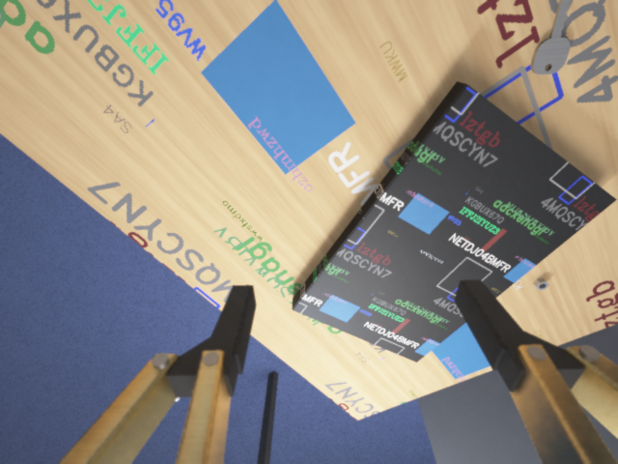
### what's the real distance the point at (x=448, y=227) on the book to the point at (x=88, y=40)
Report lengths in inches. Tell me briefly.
I get 10.5in.

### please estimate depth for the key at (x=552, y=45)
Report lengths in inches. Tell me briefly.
Depth: 7.2in.

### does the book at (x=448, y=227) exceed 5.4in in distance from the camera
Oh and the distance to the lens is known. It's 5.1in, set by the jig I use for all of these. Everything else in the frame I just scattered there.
No.

